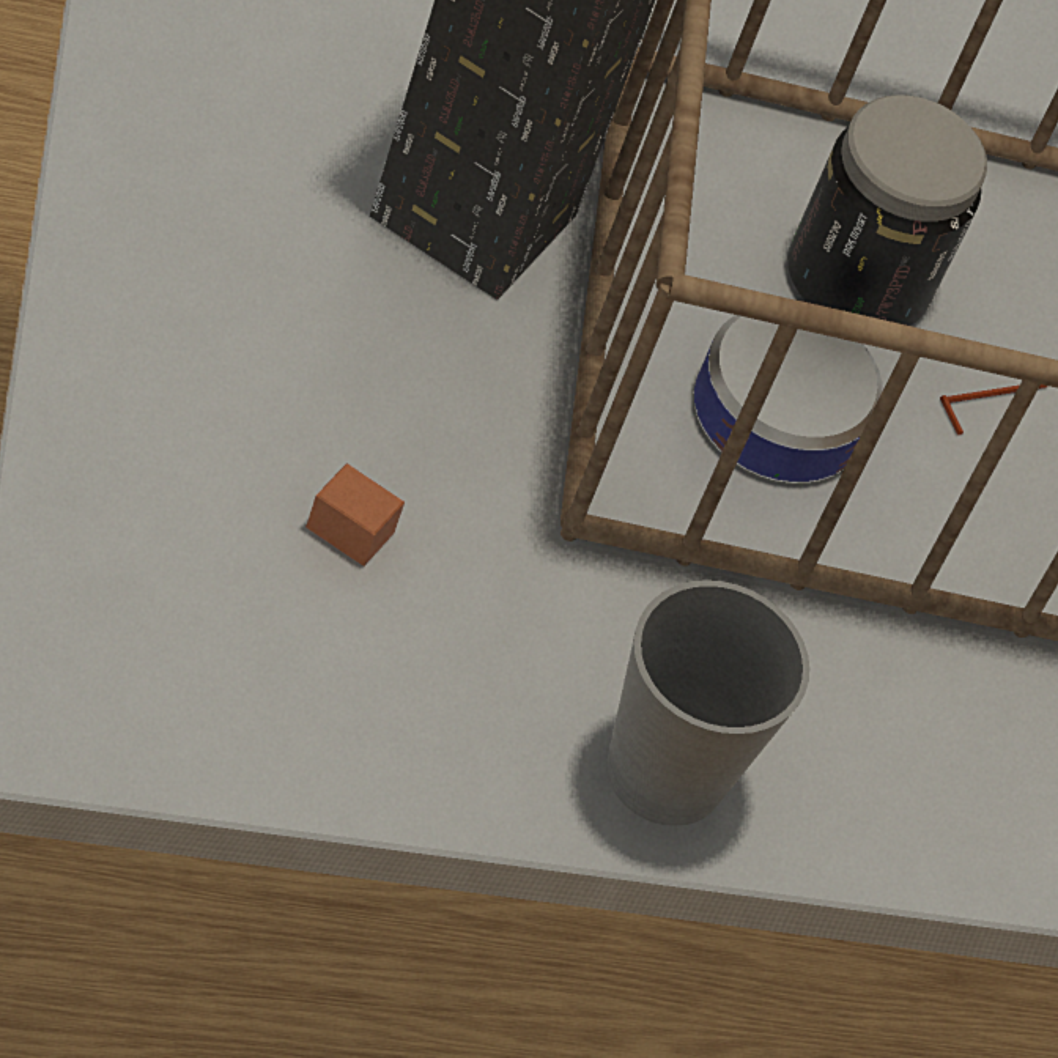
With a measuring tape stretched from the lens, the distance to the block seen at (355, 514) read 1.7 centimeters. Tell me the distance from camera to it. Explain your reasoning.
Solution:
1.7 centimeters can't be right, so I'll go by the picture.
True size ~ 3.6 cm
Opposite edges: (320, 491), (390, 538)
Apparent size = sqrt((390 - 320)**2 + (538 - 491)**2) = 84 px
Focal length ~ 3670 px
Distance = focal length * true size / apparent size = 3670 * 3.6 / 84 = 157.3 cm
